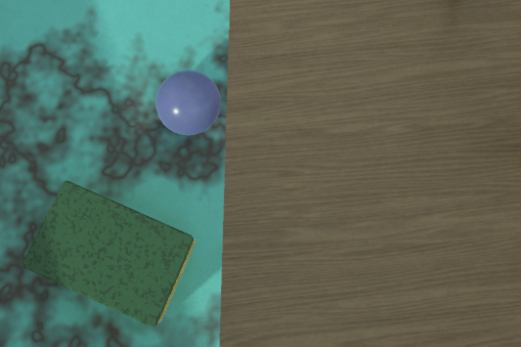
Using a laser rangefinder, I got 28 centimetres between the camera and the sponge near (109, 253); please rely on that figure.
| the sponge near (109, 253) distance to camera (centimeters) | 28 |
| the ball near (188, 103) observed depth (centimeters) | 29.7 |
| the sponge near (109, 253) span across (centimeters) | 4.7 |
